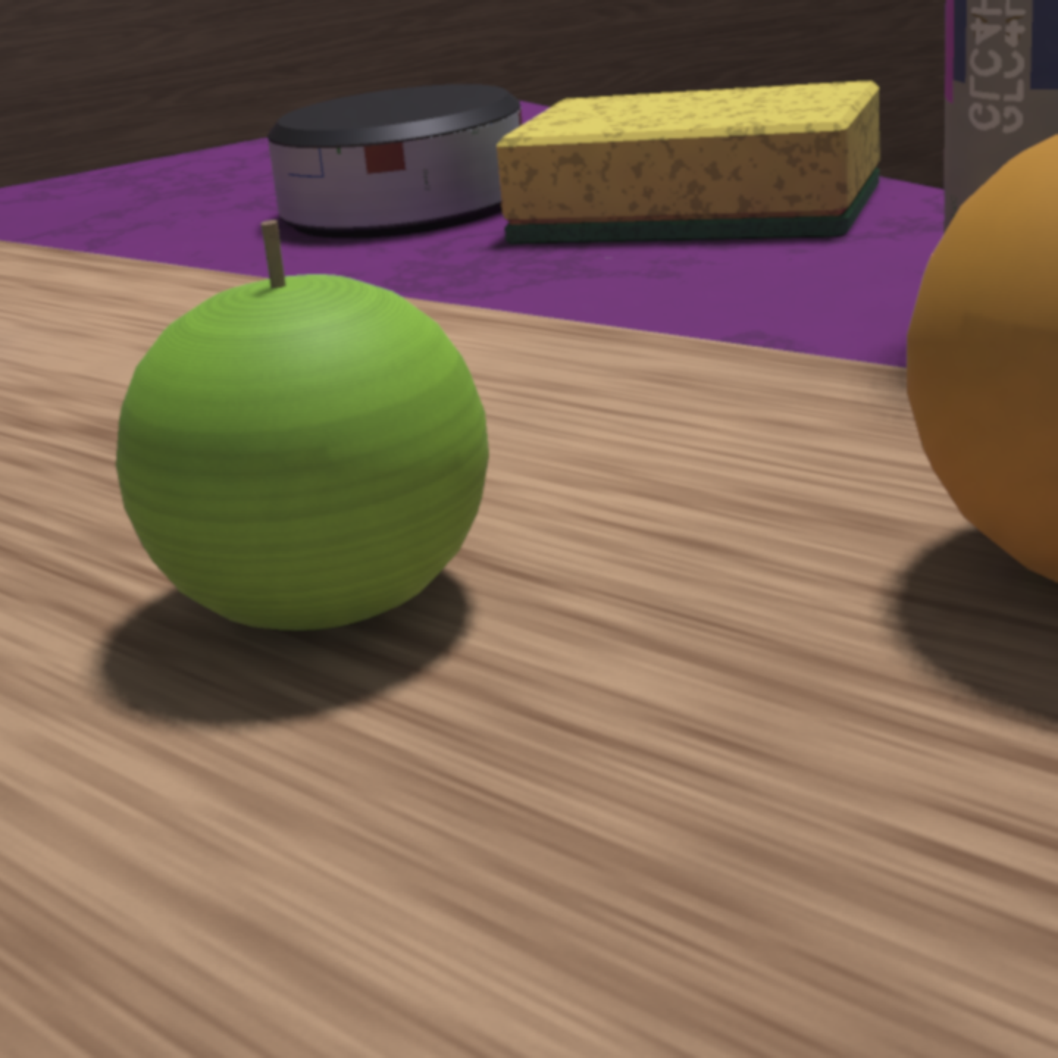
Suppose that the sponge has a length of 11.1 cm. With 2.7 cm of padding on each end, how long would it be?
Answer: 16.5 cm
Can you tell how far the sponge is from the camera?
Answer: About 46.9 cm
